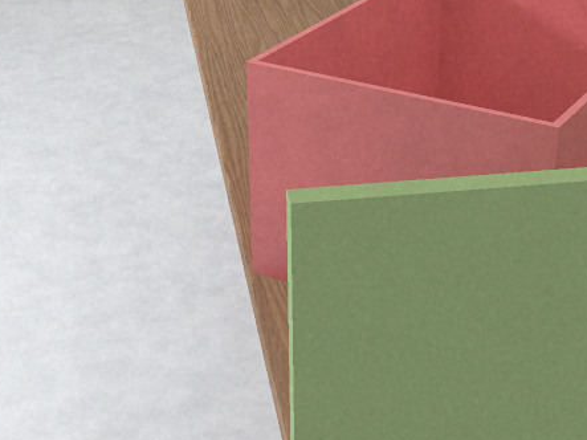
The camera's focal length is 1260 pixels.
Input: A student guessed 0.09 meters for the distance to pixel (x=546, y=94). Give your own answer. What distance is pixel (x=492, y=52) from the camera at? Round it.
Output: About 1.45 meters.
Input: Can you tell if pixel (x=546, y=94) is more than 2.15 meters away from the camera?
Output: No.
